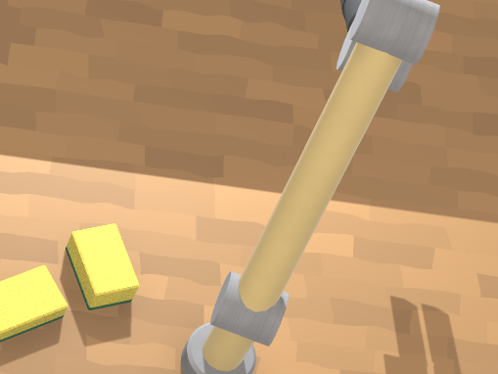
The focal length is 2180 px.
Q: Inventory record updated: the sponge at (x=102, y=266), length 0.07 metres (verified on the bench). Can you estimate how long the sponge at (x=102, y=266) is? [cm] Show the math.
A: True span = 7.0 cm (given)
Answer: 7.0 cm
